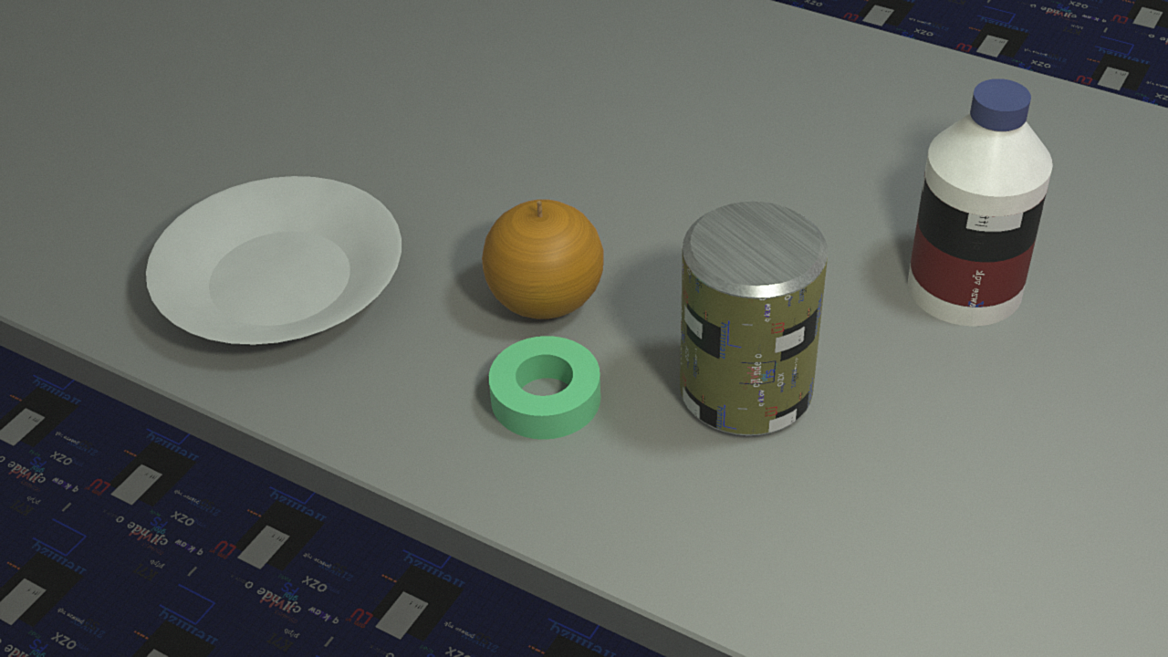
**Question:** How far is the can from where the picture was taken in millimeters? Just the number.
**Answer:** 757

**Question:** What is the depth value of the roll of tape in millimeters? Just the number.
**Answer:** 816

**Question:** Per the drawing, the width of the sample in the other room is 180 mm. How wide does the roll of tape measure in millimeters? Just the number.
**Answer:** 60

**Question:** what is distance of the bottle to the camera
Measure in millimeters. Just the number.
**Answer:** 821

